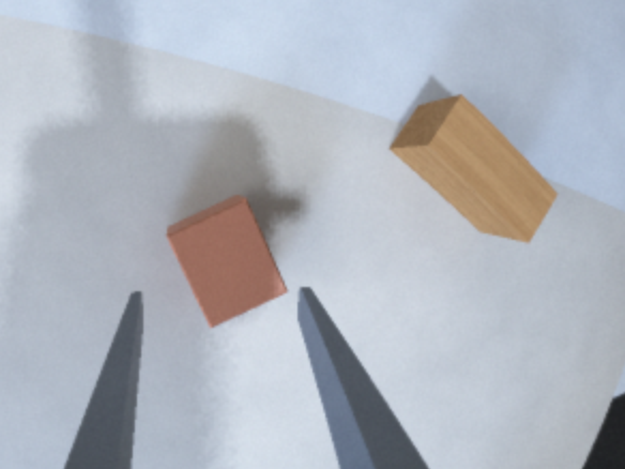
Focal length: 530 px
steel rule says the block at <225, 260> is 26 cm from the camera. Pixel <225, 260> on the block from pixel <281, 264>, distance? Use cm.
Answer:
around 6 cm
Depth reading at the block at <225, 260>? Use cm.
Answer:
26 cm
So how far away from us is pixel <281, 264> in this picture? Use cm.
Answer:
around 31 cm
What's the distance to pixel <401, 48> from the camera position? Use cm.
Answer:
around 32 cm
